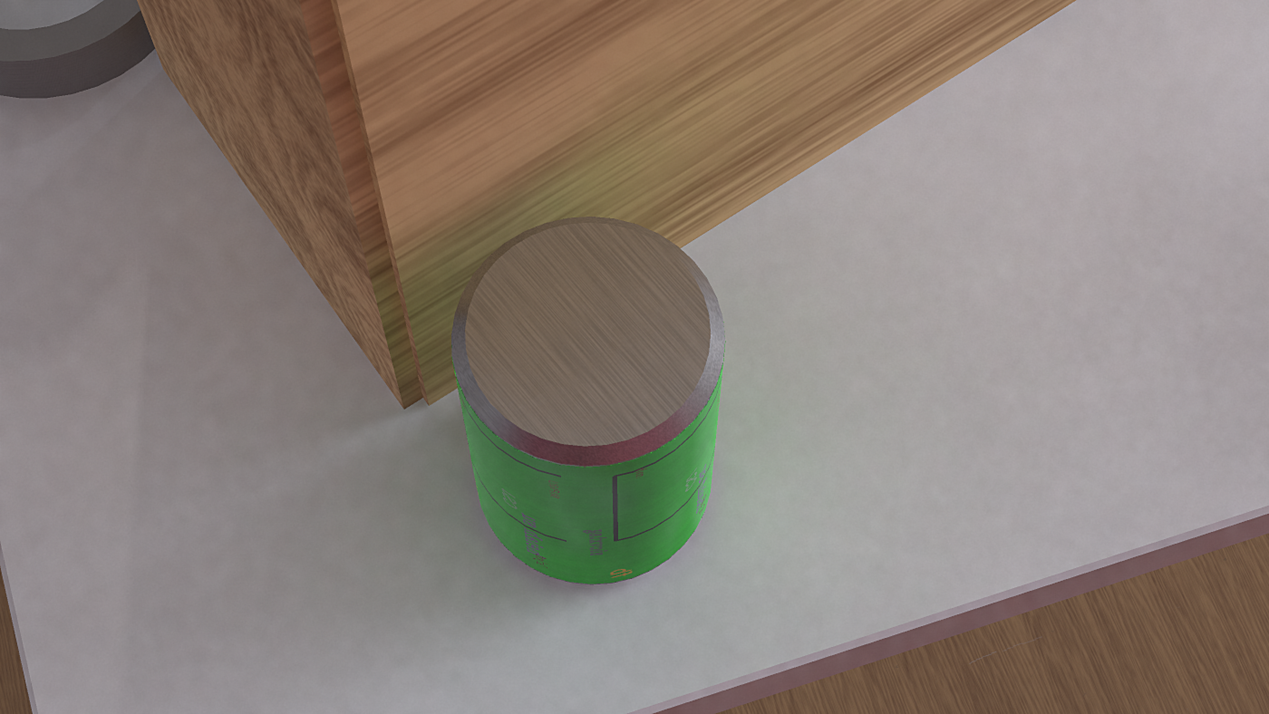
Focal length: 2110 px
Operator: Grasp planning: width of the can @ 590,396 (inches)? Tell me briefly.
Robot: The width across the can @ 590,396 works out to 2.7 inches.
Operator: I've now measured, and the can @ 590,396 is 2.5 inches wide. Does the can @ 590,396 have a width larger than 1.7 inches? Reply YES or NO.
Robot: YES
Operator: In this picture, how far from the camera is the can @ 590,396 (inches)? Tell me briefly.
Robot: The can @ 590,396 sits 20.2 inches from the camera.
